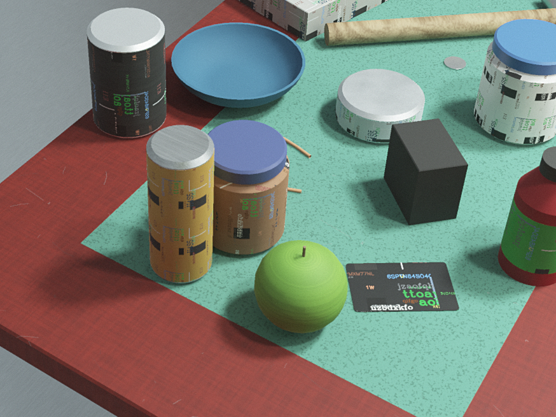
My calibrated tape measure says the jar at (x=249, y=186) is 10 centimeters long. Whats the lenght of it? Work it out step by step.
True size ≈ 10.0 cm (given)
Answer: 10.0 cm
